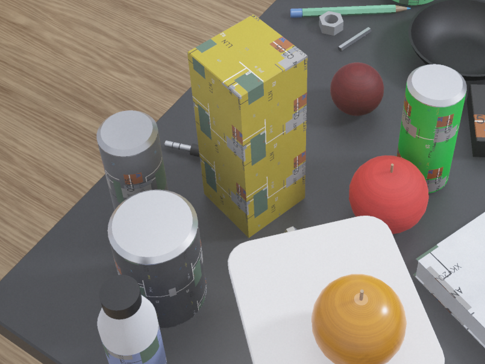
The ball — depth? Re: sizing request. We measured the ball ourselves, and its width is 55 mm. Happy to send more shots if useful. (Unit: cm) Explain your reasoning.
Real size = 5.5 cm (from the question)
Edge pixels: (338, 108), (375, 70)
Apparent size = sqrt((375 - 338)^2 + (108 - 70)^2) = 53 px
Focal length ≈ 860 px
Distance from the camera = focal length * real size / apparent size = 860 * 5.5 / 53 = 89.2 cm
